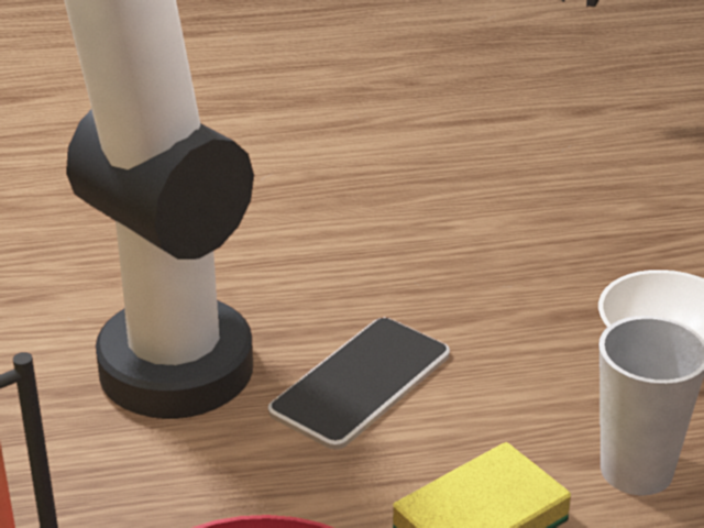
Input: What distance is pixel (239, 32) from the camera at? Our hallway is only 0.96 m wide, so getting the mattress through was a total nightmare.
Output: 1.672 m
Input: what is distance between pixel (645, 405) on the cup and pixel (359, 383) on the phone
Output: 0.239 m
